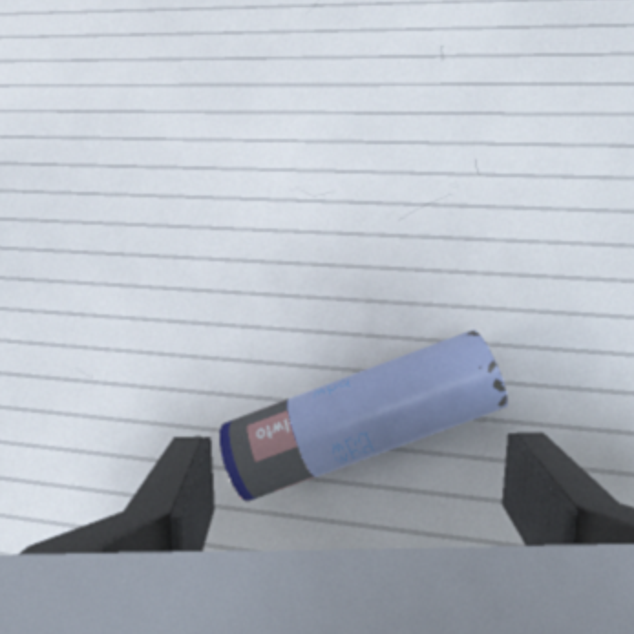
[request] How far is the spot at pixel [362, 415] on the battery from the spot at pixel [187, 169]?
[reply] 10 centimetres
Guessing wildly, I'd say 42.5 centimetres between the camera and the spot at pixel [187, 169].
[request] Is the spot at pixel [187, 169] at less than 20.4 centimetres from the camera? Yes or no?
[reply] yes
